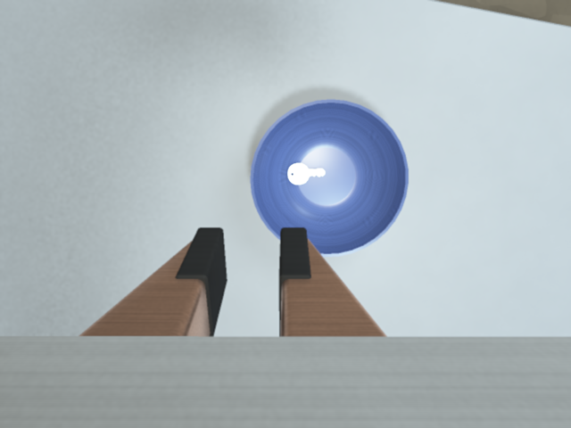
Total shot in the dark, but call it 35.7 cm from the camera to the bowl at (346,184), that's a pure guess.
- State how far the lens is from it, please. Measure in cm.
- It's about 44.4 cm away.
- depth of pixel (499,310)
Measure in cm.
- Close to 47 cm.
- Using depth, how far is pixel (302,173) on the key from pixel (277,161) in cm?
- They're about 3.2 cm apart.
